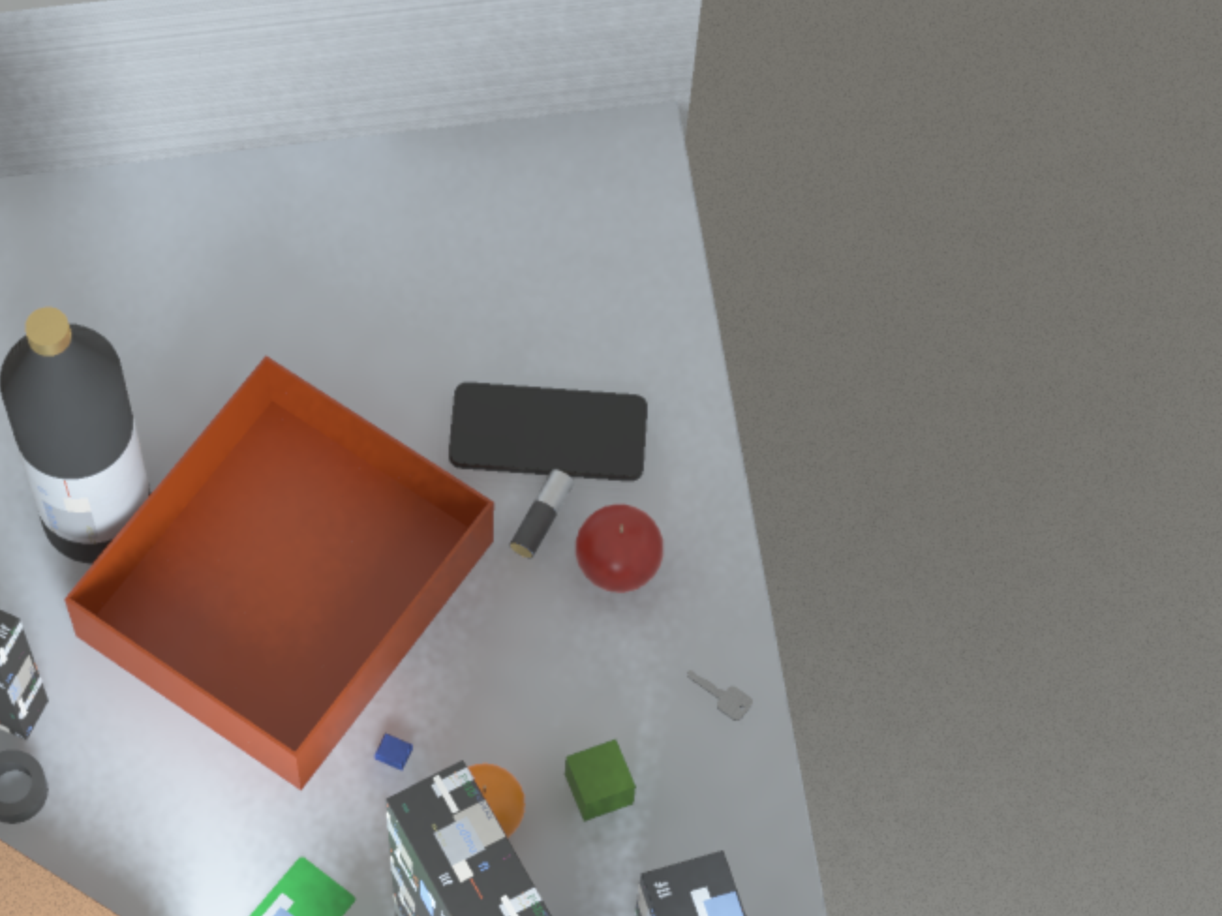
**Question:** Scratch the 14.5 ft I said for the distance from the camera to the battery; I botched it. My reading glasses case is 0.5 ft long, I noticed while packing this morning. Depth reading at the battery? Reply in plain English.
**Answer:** Looks like 7.7 ft.

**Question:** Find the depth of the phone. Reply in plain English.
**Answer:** I'd estimate 7.9 ft.

